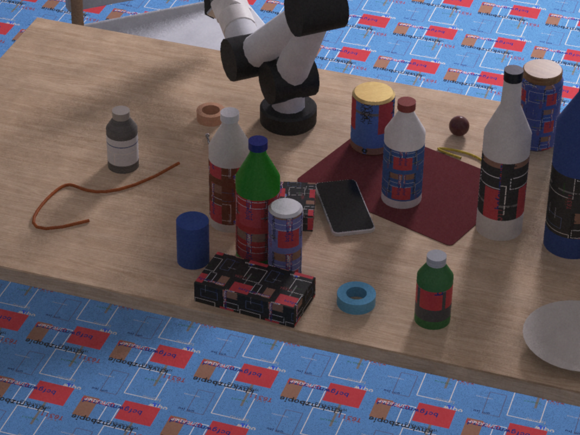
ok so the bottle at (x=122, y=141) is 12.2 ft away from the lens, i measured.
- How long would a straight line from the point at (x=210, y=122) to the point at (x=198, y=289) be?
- 2 ft
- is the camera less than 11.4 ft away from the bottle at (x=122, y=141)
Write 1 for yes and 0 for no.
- 0
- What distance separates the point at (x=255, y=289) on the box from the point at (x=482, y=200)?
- 1.6 ft
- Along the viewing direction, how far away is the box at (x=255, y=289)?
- 11.1 ft
